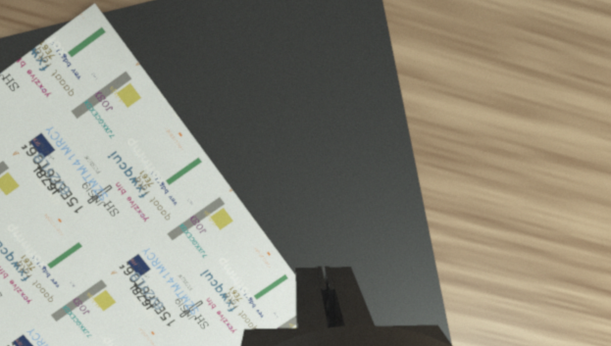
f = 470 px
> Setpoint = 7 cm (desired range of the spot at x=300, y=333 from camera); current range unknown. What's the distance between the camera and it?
9 cm
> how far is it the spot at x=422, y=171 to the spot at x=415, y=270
5 cm
